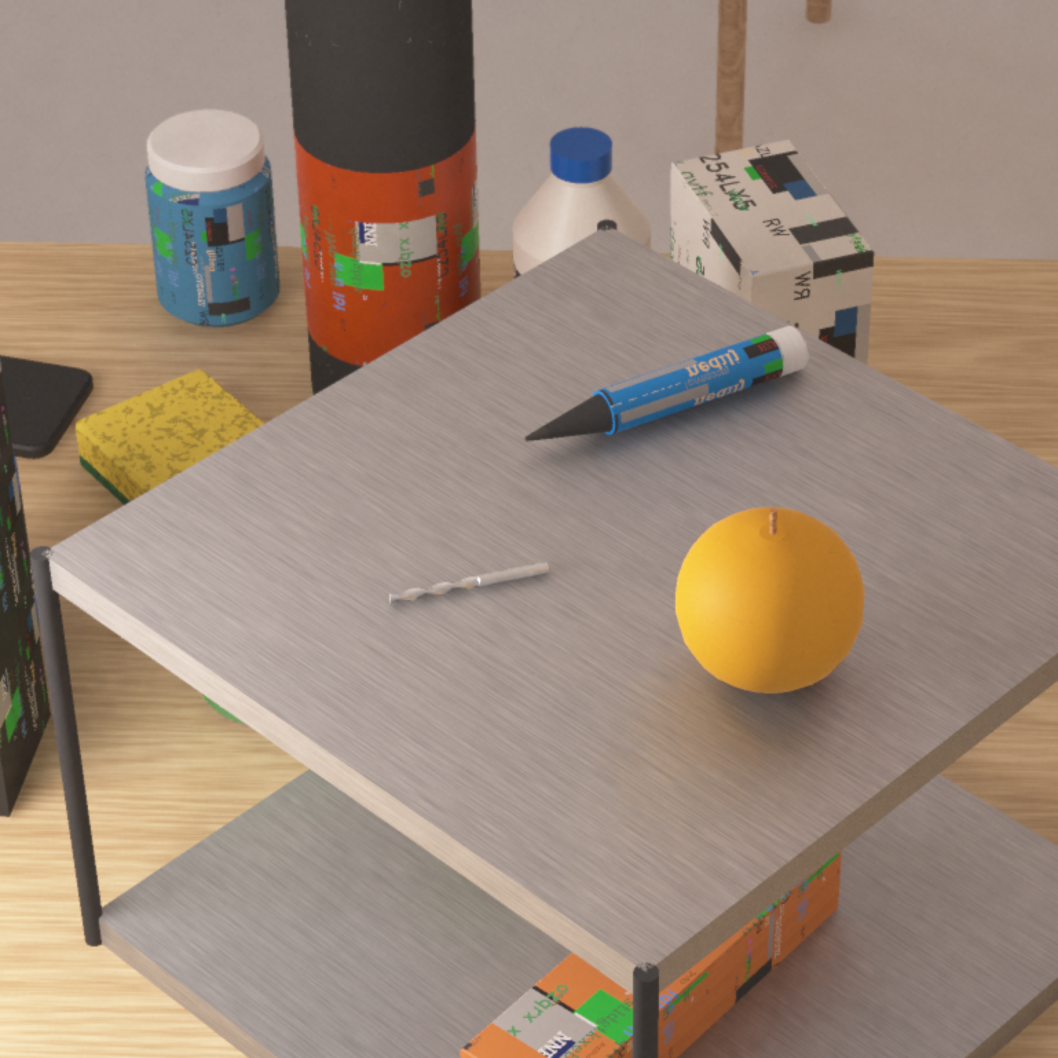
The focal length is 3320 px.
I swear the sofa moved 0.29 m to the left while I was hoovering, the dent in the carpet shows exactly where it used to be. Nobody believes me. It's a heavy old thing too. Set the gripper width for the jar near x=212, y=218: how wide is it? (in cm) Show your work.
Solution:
Distance ≈ 170.9 cm
Endpoints: (150, 225), (274, 212)
Size in the image = sqrt((274 - 150)^2 + (225 - 212)^2) = 125 px
Actual size = distance * size in the image / focal length = 170.9 * 125 / 3320 = 6.4 cm
